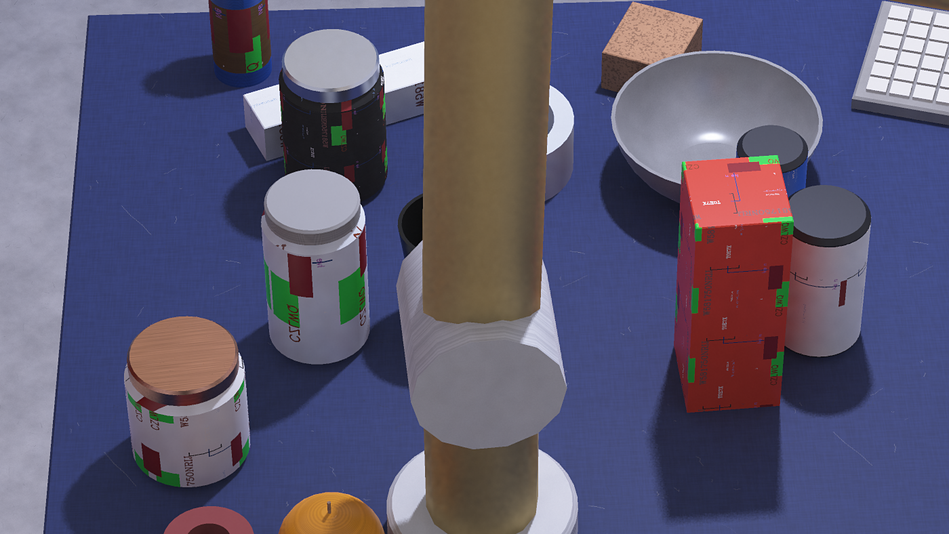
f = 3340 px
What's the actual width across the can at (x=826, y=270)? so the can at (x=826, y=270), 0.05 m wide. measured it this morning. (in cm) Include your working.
Physical size ≈ 5.0 cm (given)
No estimate is needed, so the answer is 5.0 cm.
